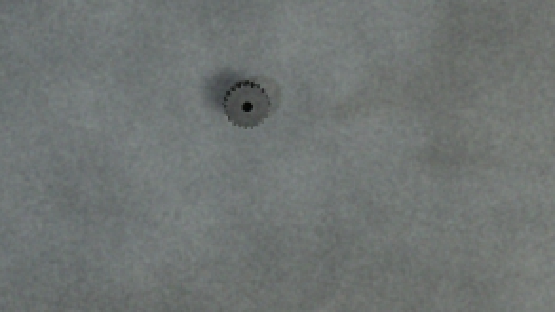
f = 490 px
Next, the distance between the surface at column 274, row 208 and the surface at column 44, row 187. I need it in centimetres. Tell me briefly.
Around 14 centimetres.
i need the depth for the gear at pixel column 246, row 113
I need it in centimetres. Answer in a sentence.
That's 26.5 centimetres.
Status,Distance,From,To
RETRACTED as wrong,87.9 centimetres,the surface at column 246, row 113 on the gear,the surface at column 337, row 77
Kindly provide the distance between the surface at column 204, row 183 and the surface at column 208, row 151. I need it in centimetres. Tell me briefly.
Just about 2 centimetres.
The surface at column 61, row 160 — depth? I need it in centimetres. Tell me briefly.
About 27.4 centimetres from the camera.
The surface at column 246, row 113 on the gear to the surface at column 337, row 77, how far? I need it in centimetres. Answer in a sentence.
That's roughly 5.6 centimetres.
